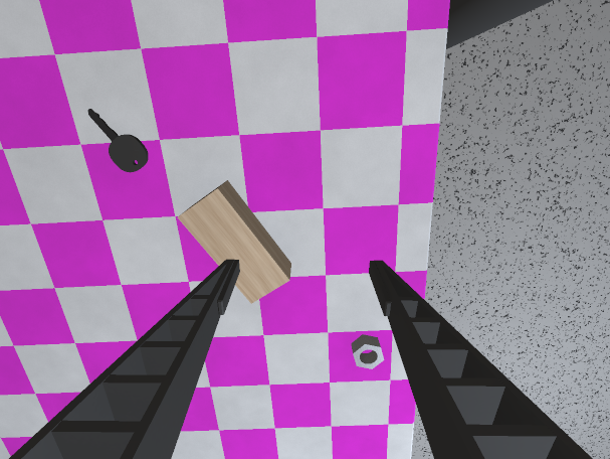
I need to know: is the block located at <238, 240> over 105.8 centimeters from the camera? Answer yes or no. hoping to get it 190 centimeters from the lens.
no
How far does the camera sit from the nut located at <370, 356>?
Maybe 29.6 centimeters.
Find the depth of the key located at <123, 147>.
The key located at <123, 147> sits about 23.2 centimeters away.
